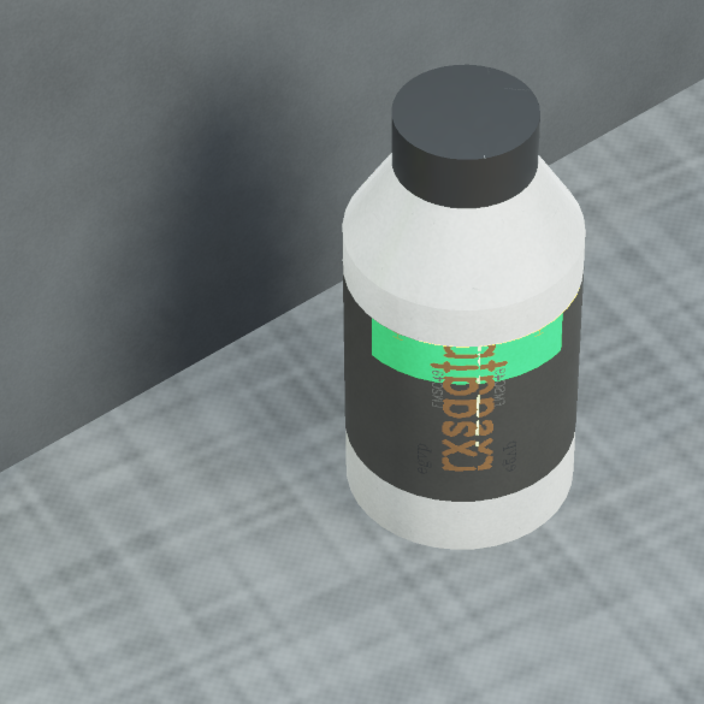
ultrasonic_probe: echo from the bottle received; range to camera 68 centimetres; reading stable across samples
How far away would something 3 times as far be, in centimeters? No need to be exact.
204
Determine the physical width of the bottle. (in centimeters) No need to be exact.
5
